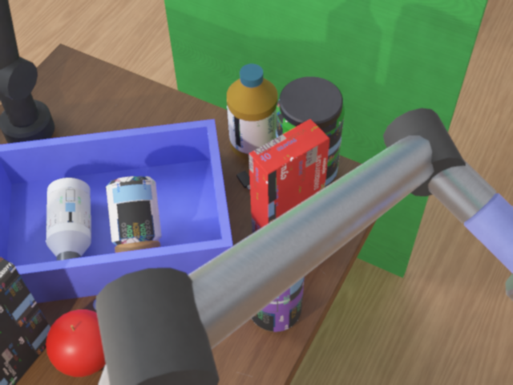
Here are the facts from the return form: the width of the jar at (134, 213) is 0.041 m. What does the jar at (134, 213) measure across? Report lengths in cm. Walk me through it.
Physical size = 4.1 cm (as stated)
So the width is 4.1 cm.
